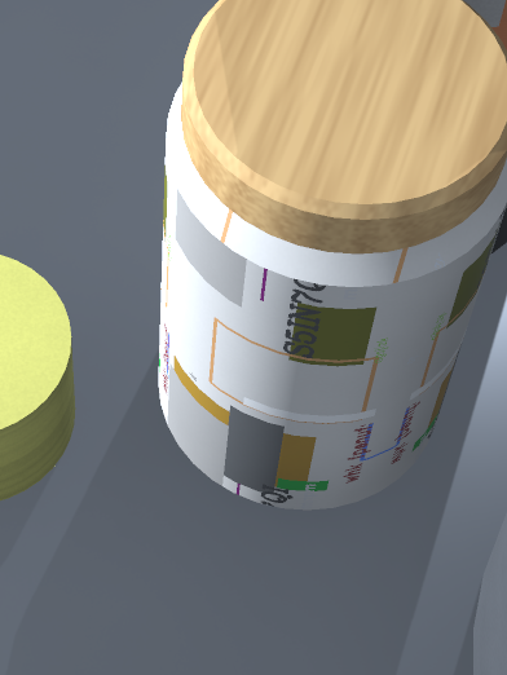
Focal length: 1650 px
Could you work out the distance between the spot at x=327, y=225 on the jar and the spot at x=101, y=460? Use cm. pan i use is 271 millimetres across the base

12.6 centimeters

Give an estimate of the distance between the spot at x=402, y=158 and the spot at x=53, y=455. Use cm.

13.6 centimeters

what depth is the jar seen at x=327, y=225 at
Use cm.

30.4 centimeters

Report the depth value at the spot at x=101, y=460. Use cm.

40.7 centimeters

